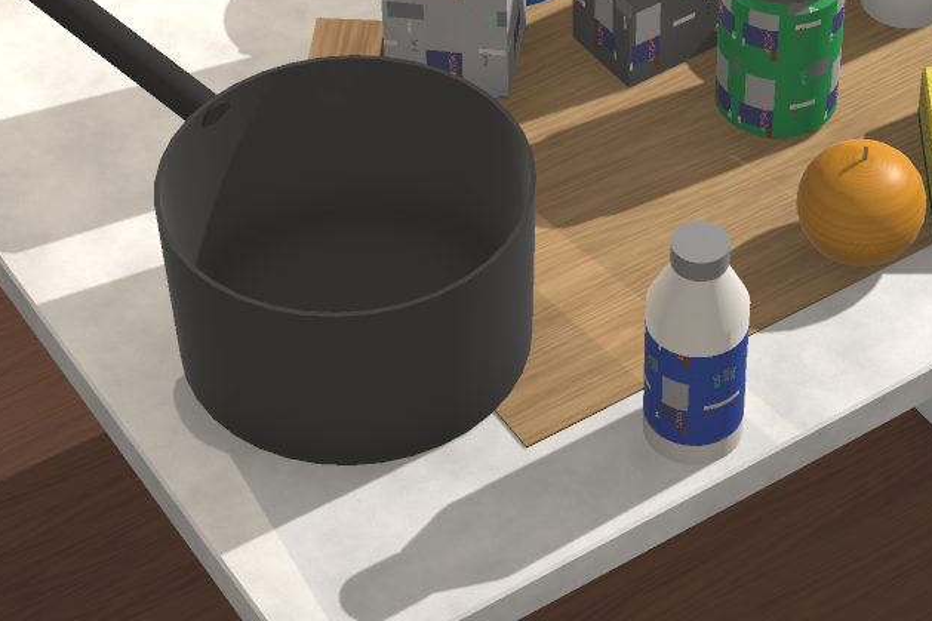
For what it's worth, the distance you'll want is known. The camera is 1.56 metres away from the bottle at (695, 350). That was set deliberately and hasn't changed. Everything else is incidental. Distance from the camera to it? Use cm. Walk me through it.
Depth = 156.0 cm (your figure)
Answer: 156.0 cm
